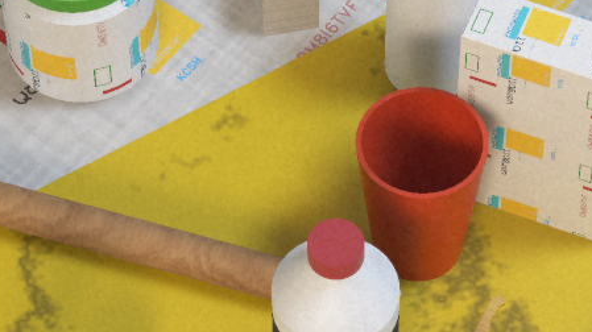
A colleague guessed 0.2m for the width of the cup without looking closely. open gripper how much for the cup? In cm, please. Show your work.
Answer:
Depth ~ 197.7 cm
Edge pixels: (365, 193), (481, 172)
Apparent size = sqrt((481 - 365)**2 + (193 - 172)**2) = 118 px
Focal length ~ 3610 px
Actual size = depth * apparent size / focal length = 197.7 * 118 / 3610 = 6.5 cm
